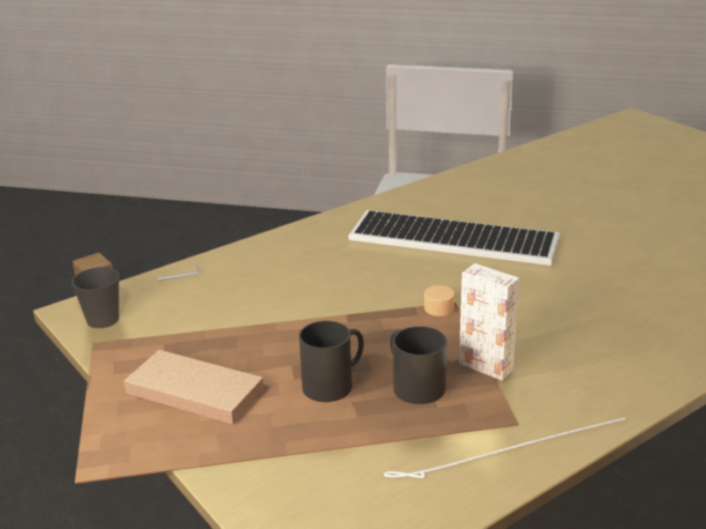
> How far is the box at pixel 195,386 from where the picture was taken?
156 centimeters
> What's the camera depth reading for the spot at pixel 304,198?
415 centimeters
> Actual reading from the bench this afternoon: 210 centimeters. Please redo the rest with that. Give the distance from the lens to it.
210 centimeters
